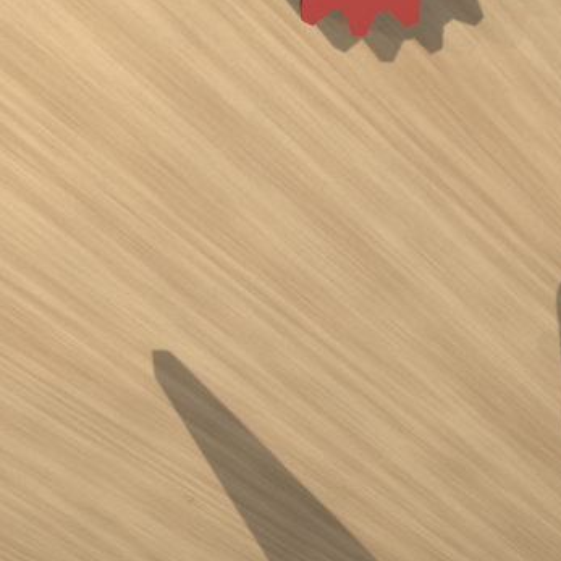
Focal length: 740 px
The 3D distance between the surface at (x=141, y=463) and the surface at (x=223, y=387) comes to 1.4 inches.
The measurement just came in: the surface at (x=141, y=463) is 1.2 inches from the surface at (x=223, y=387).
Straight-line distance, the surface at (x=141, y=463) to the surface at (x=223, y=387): 1.2 inches.
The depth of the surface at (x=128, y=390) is 6.5 inches.
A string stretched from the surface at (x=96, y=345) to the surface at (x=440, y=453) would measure 3.2 inches.
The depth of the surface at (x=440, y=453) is 6.9 inches.
